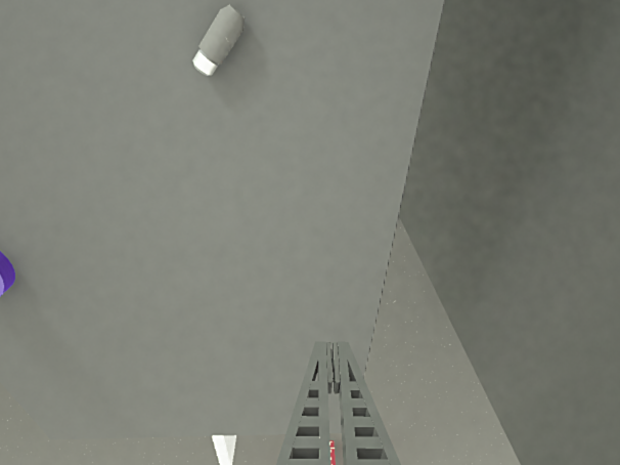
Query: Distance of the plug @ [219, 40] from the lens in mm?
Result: Somewhere near 232 millimetres.
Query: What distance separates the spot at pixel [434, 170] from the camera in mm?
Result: It's about 970 millimetres away.
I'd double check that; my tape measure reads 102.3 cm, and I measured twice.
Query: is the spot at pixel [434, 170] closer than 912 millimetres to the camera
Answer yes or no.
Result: No.
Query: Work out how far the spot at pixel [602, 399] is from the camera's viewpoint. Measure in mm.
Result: Depth: 452 millimetres.
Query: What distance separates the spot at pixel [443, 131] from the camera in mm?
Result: 960 millimetres from the camera.
